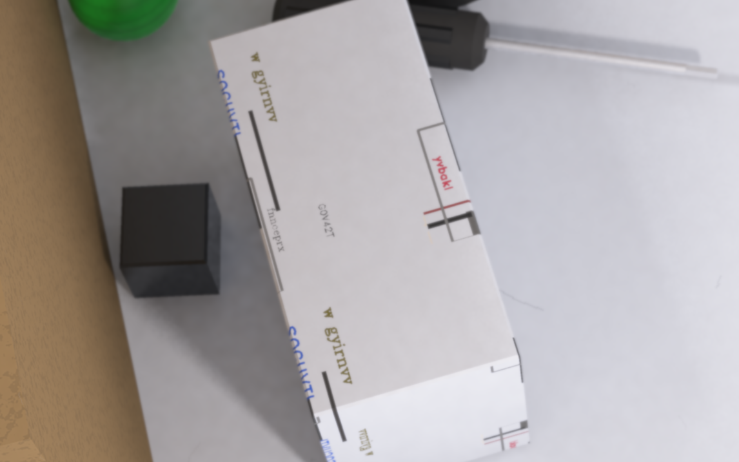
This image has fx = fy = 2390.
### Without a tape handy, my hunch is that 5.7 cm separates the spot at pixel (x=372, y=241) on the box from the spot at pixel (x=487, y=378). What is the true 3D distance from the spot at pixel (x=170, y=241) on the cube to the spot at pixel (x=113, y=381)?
about 6.6 cm

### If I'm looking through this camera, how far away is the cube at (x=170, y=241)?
about 73.3 cm

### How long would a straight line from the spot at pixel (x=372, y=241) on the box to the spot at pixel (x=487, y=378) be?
about 5 cm

